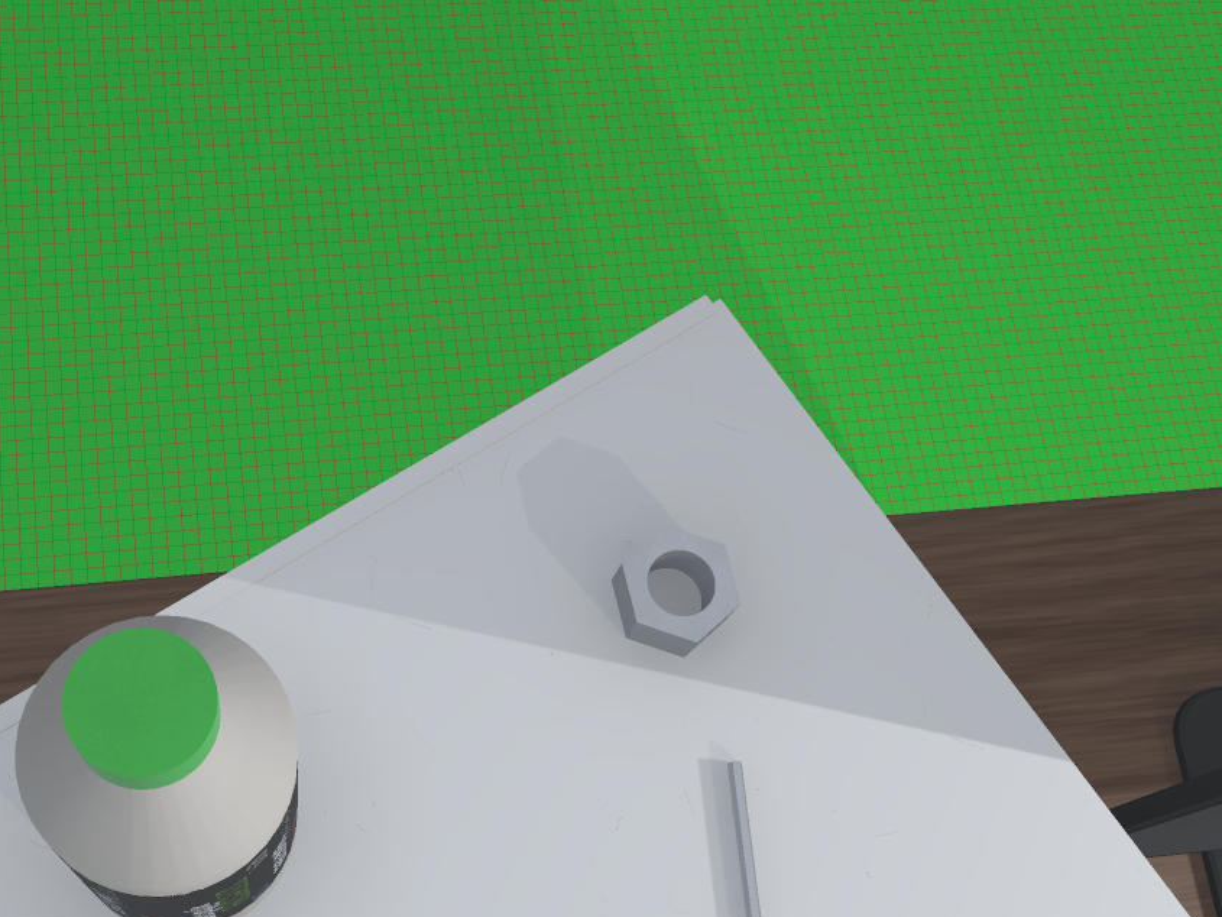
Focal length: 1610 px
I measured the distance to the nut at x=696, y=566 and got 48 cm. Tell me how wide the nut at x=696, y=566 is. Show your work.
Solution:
Depth ≈ 48.0 cm (as stated)
Opposite edges: (625, 635), (723, 546)
Size in the image = sqrt((723 - 625)^2 + (635 - 546)^2) = 132 px
Physical size = depth * size in the image / focal length = 48.0 * 132 / 1610 = 3.9 cm
